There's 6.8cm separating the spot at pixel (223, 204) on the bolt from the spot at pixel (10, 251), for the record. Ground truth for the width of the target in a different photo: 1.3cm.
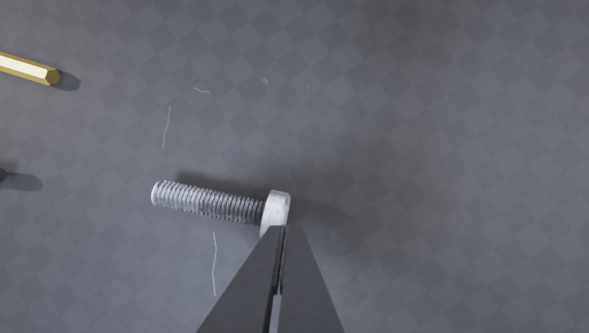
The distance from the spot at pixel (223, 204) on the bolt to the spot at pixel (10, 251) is 6.8cm.
